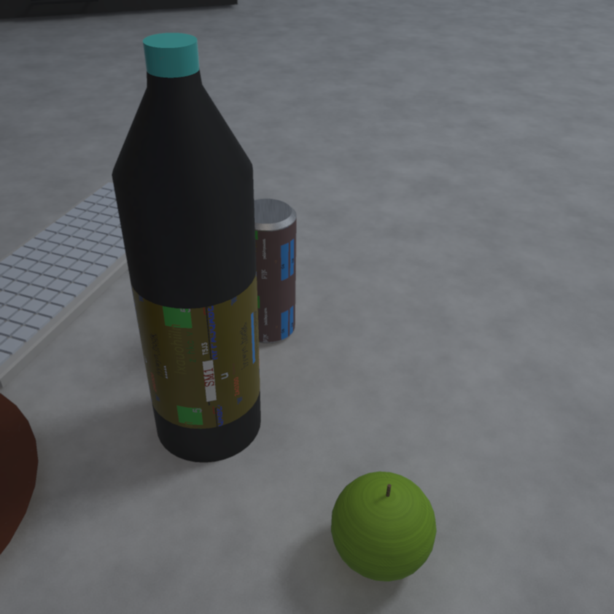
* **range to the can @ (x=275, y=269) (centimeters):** 57.9
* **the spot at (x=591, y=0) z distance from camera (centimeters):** 183.8
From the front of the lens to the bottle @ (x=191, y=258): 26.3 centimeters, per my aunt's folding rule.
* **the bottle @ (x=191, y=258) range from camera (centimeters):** 26.3
